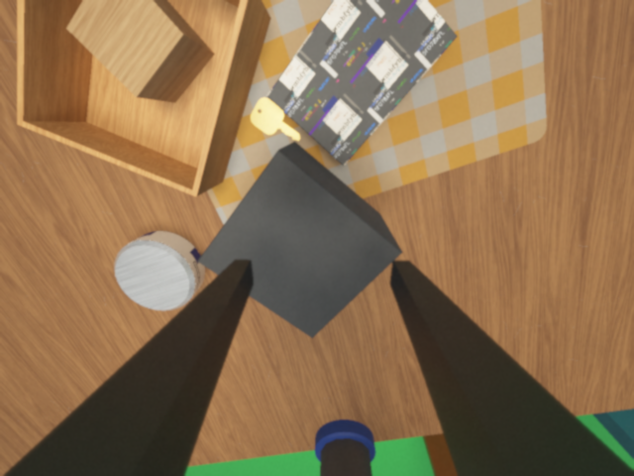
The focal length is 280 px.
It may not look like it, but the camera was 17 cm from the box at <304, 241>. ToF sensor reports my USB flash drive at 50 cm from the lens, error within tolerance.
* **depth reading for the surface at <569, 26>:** 19.2 cm
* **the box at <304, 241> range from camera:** 17 cm
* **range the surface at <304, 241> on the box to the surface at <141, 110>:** 17.4 cm
